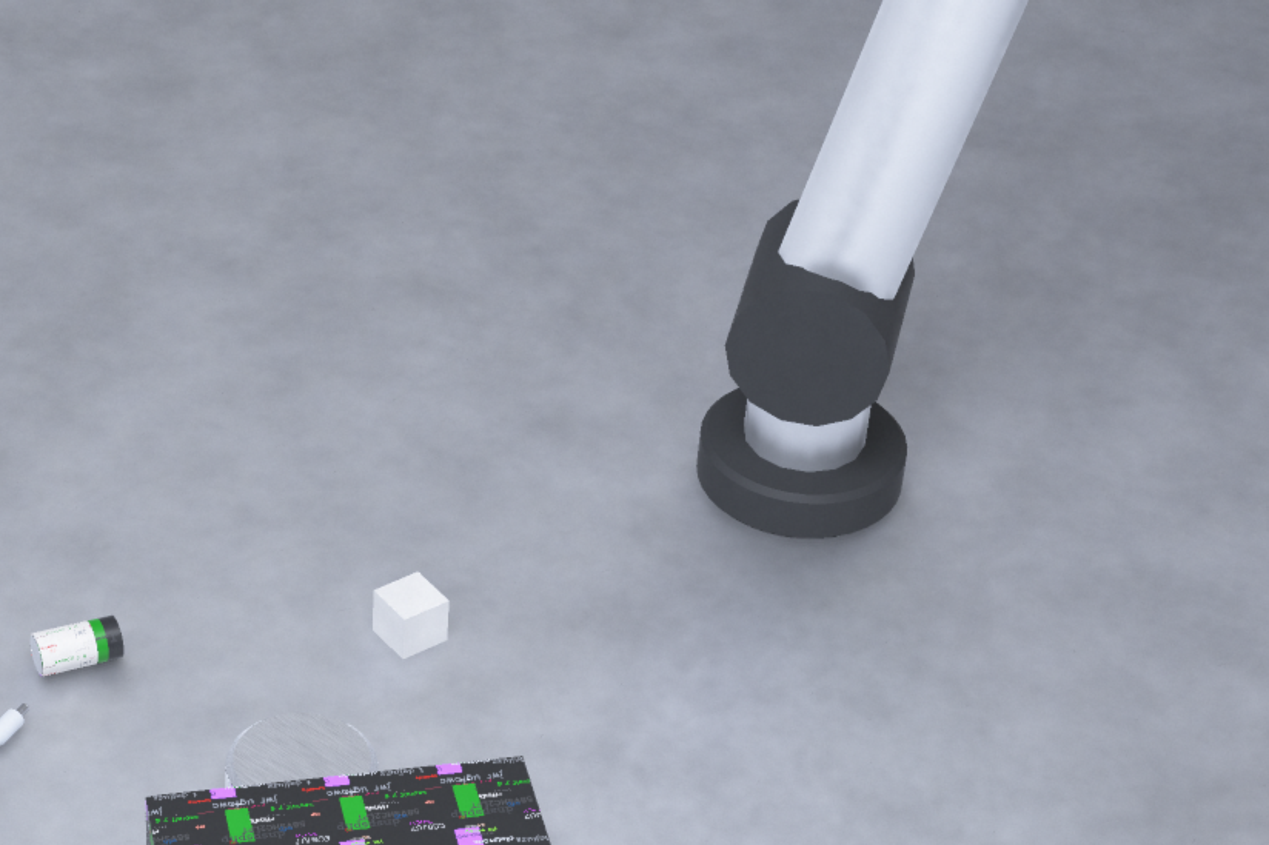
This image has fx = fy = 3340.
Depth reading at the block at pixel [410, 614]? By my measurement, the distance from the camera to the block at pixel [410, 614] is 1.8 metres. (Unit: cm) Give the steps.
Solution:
Depth ≈ 180.0 cm, as given
There's nothing to calculate: the depth is 180.0 cm.
